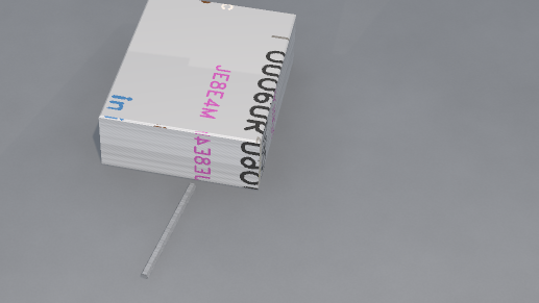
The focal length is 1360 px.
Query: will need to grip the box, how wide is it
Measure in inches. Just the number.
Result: 2.9
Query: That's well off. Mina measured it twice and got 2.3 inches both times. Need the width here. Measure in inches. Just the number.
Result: 2.3
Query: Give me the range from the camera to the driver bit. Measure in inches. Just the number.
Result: 17.2
